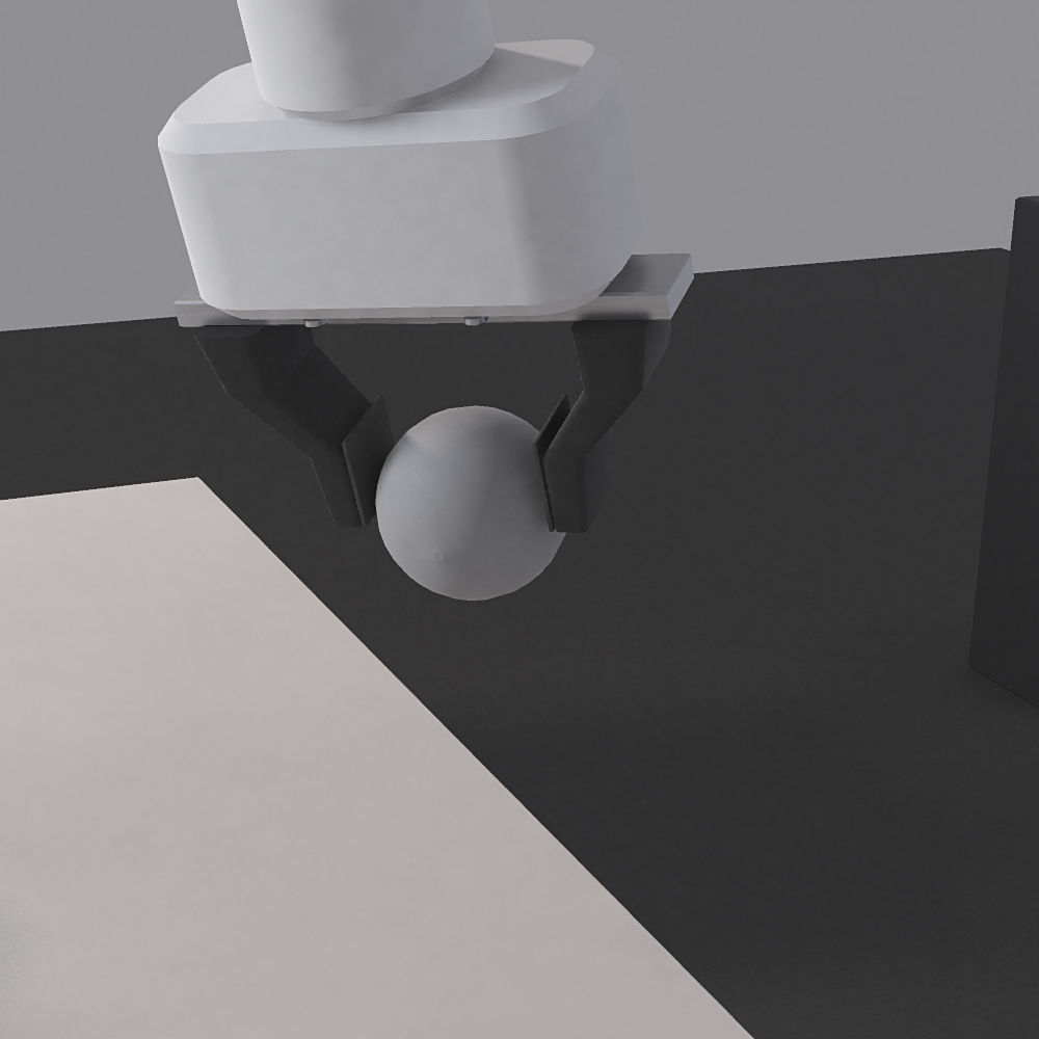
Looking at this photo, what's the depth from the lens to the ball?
Approximately 0.412 meters.
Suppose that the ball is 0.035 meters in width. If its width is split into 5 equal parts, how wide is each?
That comes to 0.007 meters.
